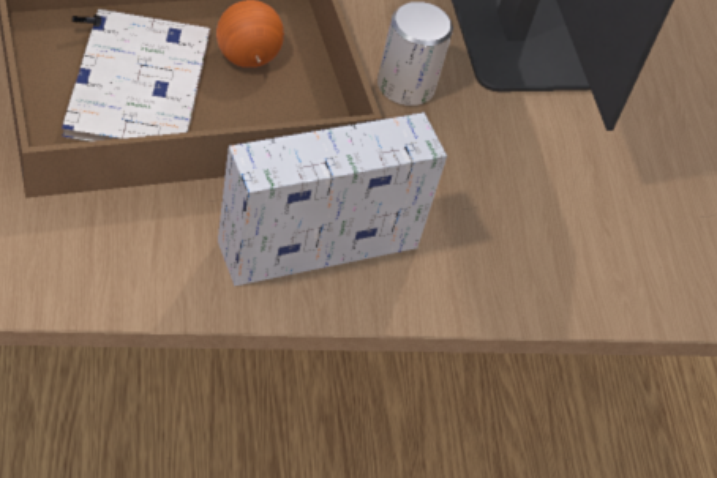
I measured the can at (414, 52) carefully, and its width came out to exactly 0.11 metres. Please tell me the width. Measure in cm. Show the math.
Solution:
Real span = 11.0 cm (as stated)
There's nothing to calculate: the width is 11.0 cm.
